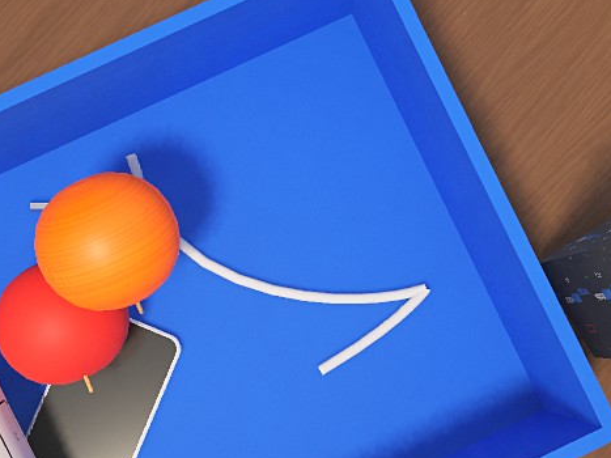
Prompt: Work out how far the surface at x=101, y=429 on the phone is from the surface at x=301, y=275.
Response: The straight-line distance between the surface at x=101, y=429 on the phone and the surface at x=301, y=275 is 15.8 centimeters.

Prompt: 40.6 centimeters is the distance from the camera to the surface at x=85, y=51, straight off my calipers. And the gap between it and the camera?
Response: In camera coordinates, the surface at x=85, y=51 has a depth of 40.6 centimeters.

